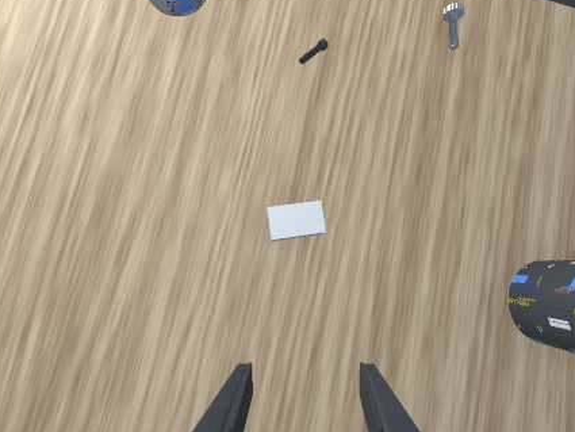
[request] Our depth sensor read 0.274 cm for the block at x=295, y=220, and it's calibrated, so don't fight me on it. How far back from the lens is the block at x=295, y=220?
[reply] Roughly 0.274m. The 0.274 cm figure must have the wrong number or unit.
